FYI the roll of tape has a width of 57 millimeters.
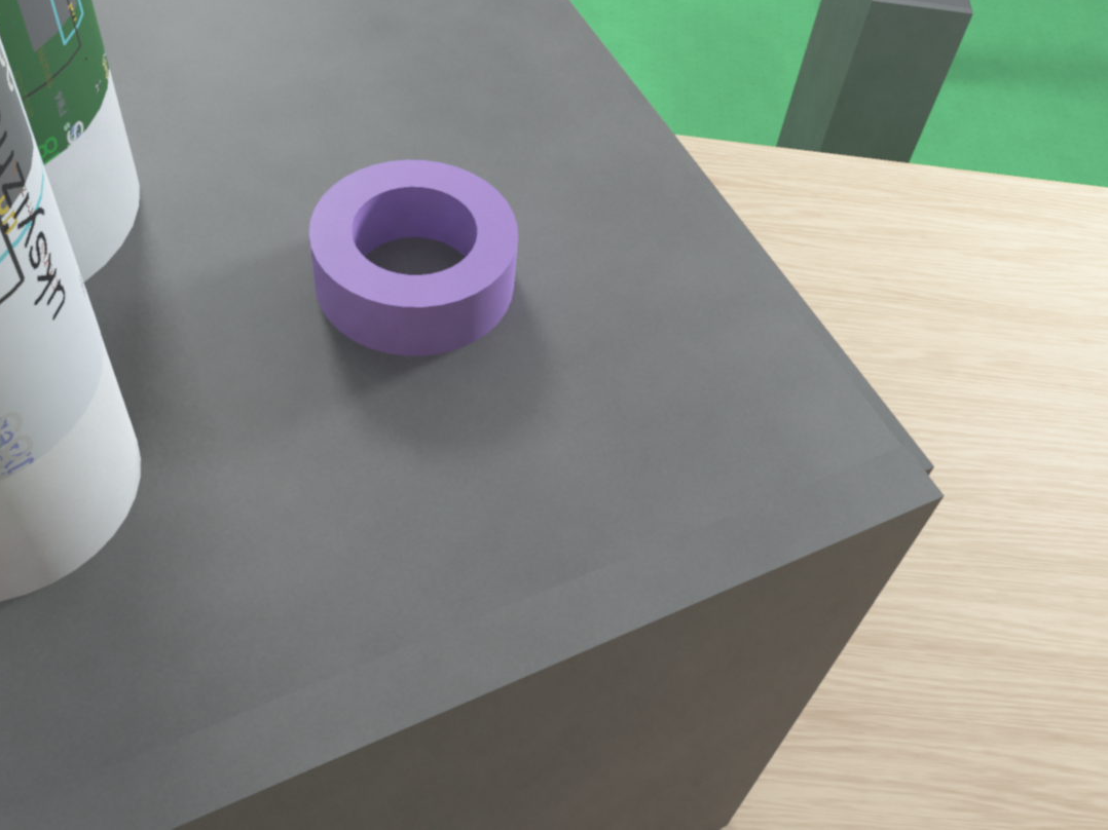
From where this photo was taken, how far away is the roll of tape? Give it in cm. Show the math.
Physical size = 5.7 cm (your figure)
Edge pixels: (311, 258), (515, 258)
Size in pixels = 515 - 311 = 204 px
Focal length: about 1150 px
Distance from the camera = focal length * physical size / size in pixels = 1150 * 5.7 / 204 = 32.1 cm
